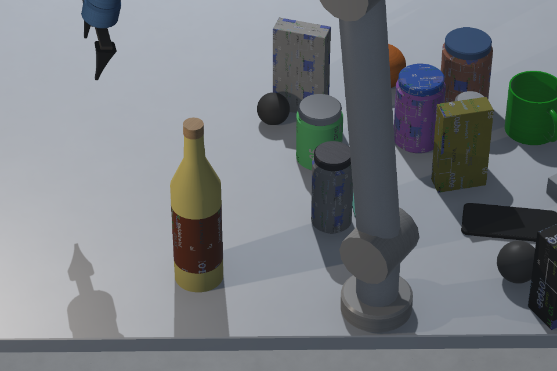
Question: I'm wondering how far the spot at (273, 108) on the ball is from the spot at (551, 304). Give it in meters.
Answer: about 0.63 m

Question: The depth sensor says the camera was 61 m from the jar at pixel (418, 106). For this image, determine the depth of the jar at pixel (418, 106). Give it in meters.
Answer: It looks closer to 2.87 m, so I'd double-check that 61 m.

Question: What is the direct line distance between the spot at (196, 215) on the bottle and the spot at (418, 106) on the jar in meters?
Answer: about 0.49 m

